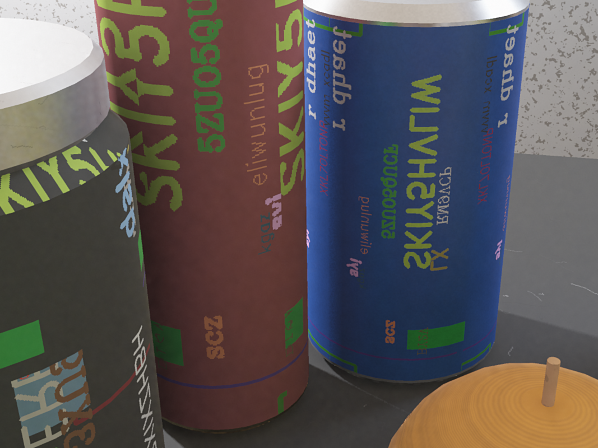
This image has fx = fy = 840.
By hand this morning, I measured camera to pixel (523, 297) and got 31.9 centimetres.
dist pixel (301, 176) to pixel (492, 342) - 9.6 centimetres
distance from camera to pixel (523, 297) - 31.9 centimetres
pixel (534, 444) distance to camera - 15.7 centimetres
